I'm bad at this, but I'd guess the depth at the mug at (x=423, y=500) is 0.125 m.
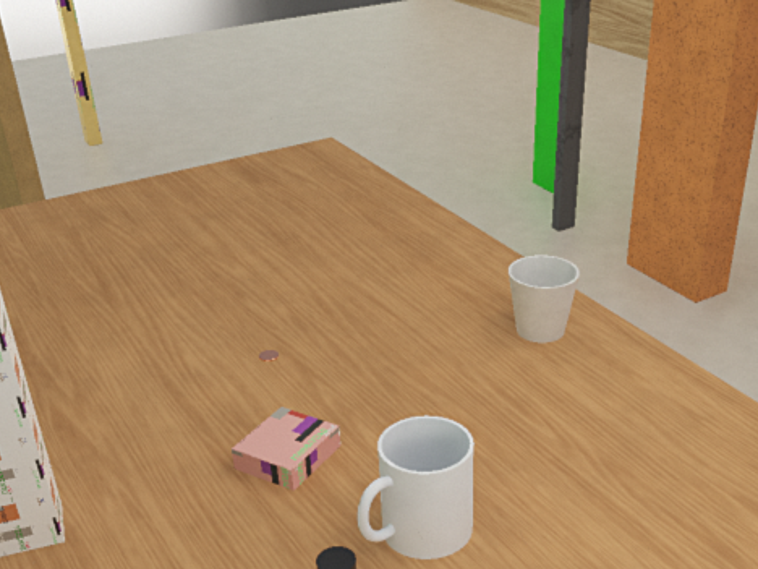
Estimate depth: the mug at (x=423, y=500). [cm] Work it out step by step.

Physical size ≈ 9.6 cm
Edge pixels: (368, 487), (472, 487)
Size in the image = 472 − 368 = 104 px
Focal length ≈ 1010 px
Depth = focal length × physical size / size in the image = 1010 × 9.6 / 104 = 93.2 cm
